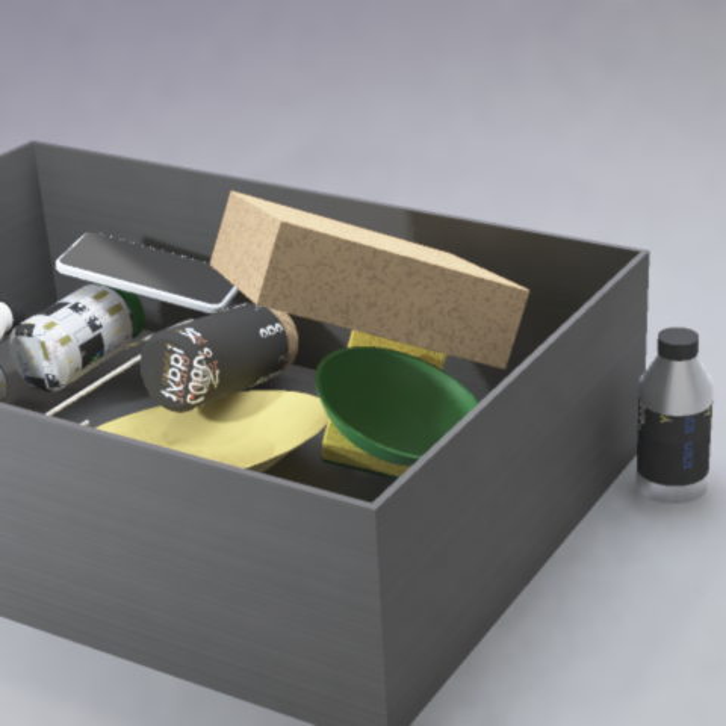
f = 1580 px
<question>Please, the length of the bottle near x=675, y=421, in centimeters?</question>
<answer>Roughly 13.3 cm.</answer>
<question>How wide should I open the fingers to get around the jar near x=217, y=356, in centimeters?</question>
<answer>It's about 6.5 cm across.</answer>
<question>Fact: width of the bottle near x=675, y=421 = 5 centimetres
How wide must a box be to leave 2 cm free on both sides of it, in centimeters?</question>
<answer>That comes to 9 cm.</answer>
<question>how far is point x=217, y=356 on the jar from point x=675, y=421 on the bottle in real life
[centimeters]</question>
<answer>34.2 cm</answer>
